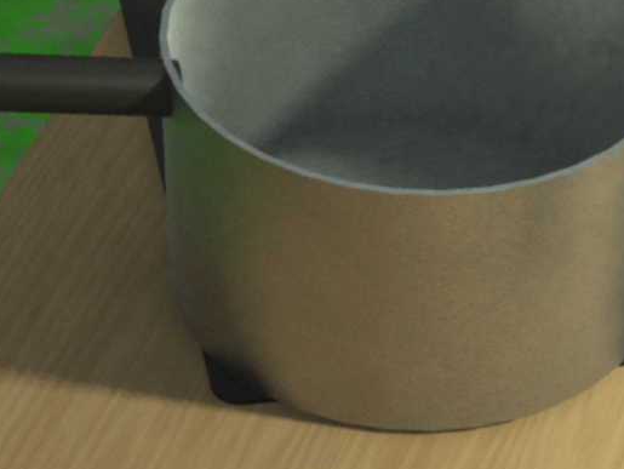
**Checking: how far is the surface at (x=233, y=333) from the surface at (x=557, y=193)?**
0.15 m

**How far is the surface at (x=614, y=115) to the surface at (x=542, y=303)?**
0.14 m

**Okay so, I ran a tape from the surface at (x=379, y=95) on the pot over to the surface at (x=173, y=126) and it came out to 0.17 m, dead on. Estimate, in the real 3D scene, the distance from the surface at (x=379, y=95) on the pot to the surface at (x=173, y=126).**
0.17 m

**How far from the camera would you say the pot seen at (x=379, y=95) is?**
1.6 m

